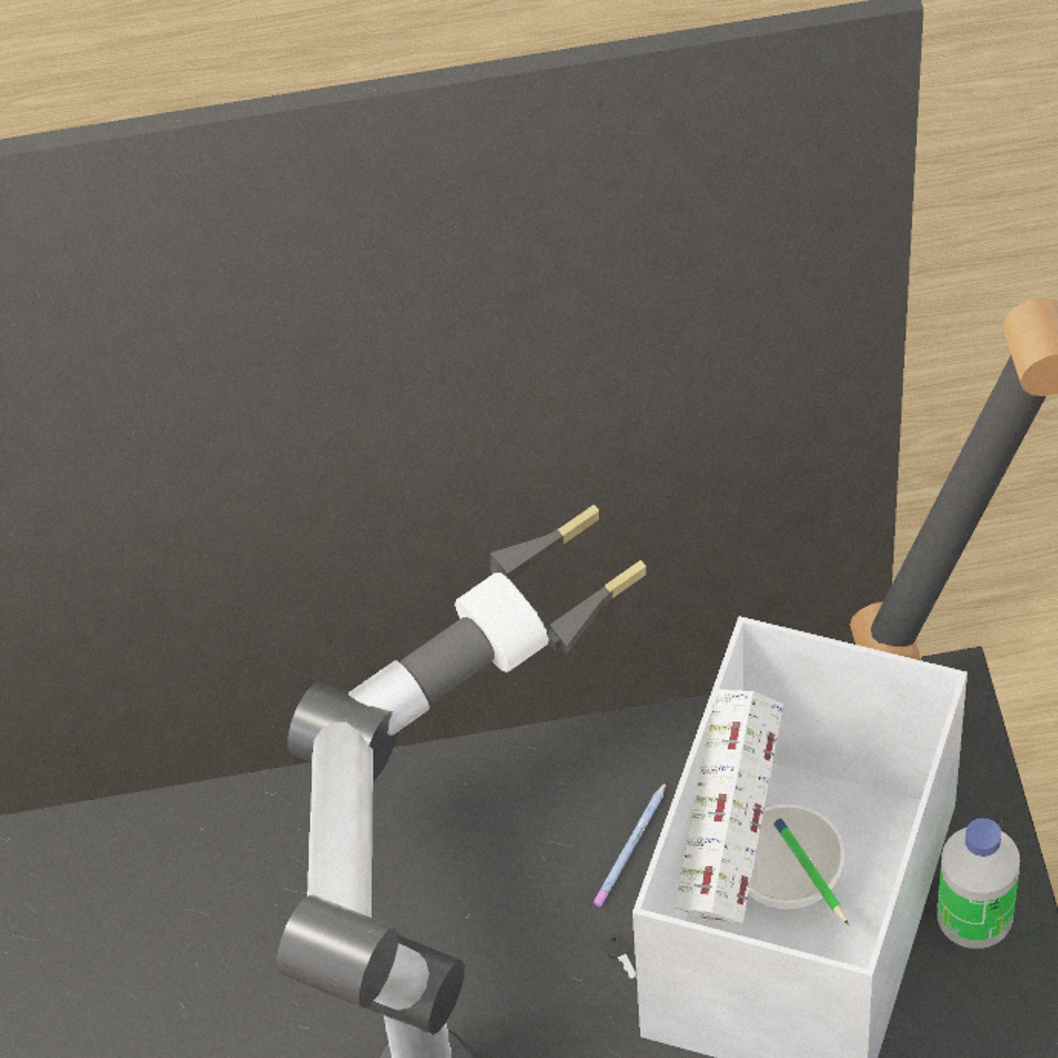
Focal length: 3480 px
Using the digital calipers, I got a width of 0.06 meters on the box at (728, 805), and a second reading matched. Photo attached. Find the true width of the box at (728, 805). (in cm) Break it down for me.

Actual span = 6.0 cm (your figure)
So the width is 6.0 cm.
